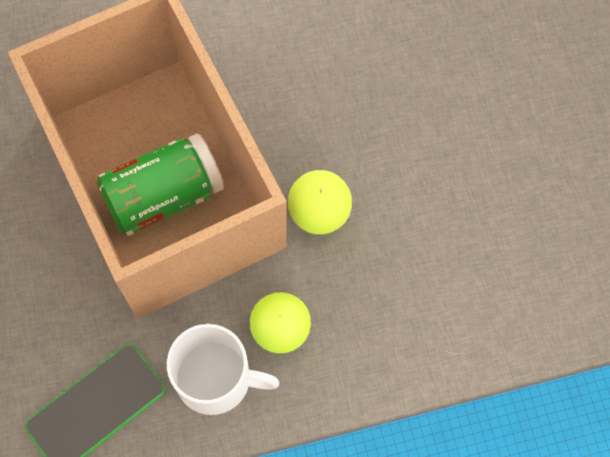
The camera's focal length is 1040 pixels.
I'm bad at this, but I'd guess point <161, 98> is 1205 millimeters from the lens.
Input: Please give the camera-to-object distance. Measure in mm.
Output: It's 1333 millimeters away.
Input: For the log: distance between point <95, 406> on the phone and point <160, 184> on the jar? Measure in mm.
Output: About 269 millimeters apart.
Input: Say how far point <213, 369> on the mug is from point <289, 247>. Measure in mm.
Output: My estimate is 178 millimeters.
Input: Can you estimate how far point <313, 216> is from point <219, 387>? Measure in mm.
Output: Just about 230 millimeters.
